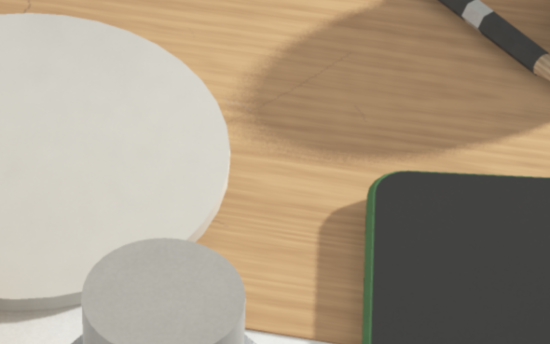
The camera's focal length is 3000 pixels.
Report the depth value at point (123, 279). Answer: It's about 21.8 in away.
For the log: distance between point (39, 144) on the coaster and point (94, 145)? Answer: Somewhere around 0.5 in.
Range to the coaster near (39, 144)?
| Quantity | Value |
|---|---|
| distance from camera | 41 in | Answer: That's 41 in.
